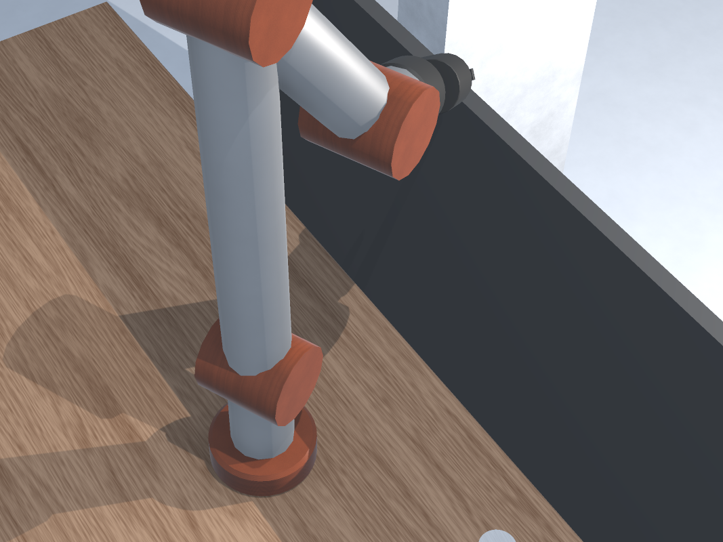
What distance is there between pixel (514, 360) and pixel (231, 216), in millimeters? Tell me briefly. Straight-line distance, pixel (514, 360) to pixel (231, 216): 605 millimeters.
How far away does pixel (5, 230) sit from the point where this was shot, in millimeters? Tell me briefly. Relative to the camera, pixel (5, 230) sits at a depth of 1550 millimeters.
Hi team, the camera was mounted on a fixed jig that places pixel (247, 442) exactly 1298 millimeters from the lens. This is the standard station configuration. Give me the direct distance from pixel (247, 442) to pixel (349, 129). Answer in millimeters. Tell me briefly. As the crow flies, pixel (247, 442) to pixel (349, 129) is 372 millimeters.
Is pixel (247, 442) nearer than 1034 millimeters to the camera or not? No
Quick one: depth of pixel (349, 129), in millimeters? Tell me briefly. Seen from the camera, pixel (349, 129) lies at a depth of 1070 millimeters.
